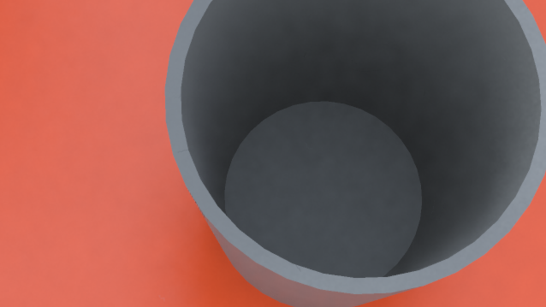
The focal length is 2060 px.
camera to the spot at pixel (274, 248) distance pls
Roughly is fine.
0.47 meters
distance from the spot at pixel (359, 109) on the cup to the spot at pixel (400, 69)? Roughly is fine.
0.03 meters
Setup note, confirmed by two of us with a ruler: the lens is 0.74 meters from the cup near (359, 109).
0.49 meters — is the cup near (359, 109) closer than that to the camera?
No
